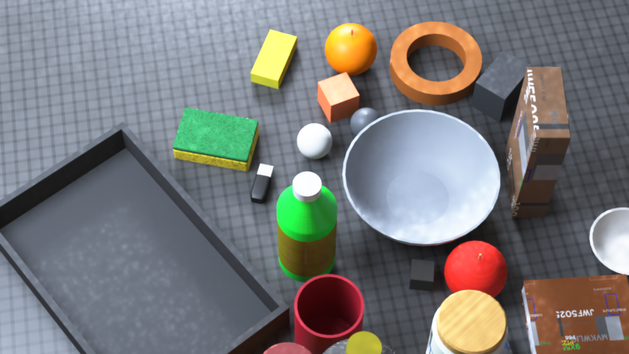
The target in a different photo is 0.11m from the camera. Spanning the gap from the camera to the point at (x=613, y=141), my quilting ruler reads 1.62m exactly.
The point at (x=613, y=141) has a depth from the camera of 1.62m.
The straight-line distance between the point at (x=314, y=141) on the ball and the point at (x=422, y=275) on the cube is 0.23m.
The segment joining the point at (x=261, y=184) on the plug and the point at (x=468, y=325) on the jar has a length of 0.38m.
